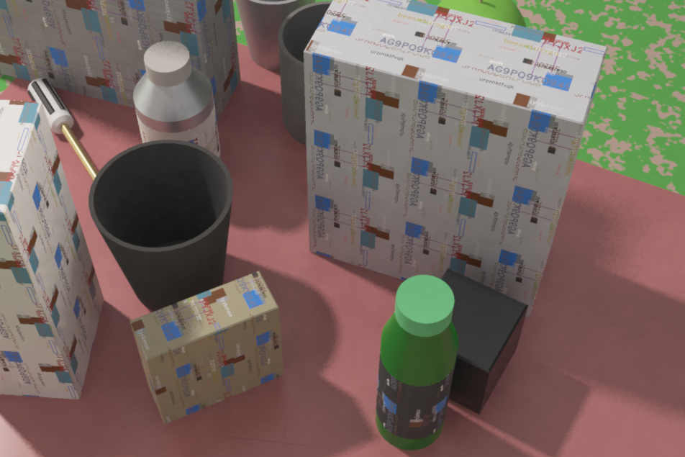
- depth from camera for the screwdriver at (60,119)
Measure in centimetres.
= 77.1
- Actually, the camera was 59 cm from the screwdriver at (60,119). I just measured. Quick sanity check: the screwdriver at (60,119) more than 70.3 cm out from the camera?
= no
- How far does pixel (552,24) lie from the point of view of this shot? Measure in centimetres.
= 66.1
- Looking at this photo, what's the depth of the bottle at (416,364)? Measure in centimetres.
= 42.3
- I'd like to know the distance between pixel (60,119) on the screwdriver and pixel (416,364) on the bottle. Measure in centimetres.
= 28.1
